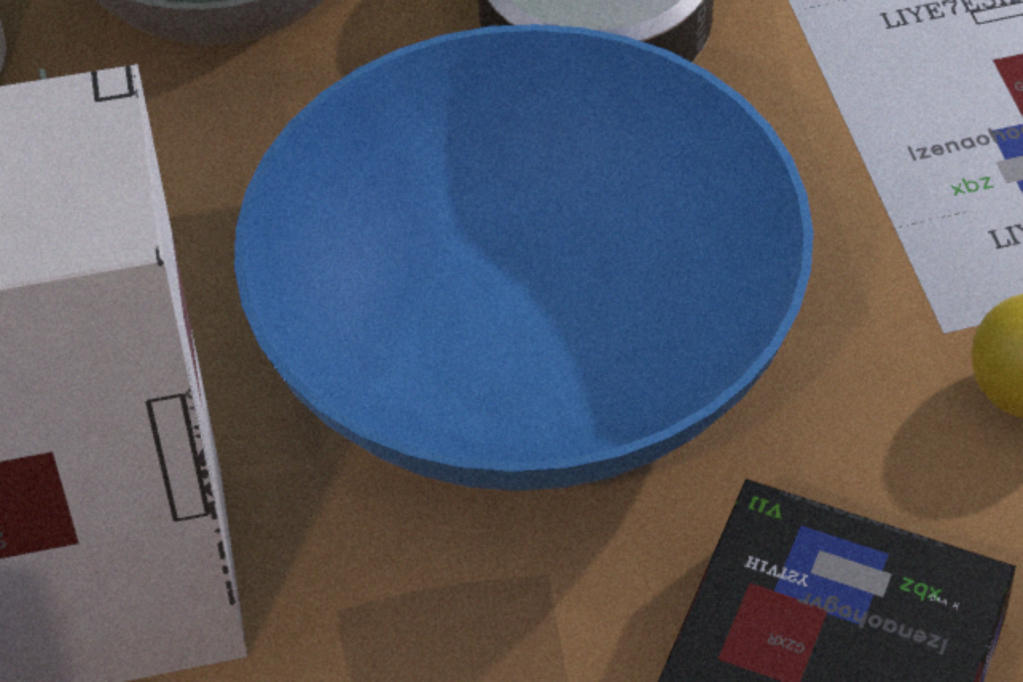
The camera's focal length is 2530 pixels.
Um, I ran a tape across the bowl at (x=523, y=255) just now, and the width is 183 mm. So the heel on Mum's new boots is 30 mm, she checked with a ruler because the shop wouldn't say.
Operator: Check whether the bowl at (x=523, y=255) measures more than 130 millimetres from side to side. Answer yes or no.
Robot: Yes.
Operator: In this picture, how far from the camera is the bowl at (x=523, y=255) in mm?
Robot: 871
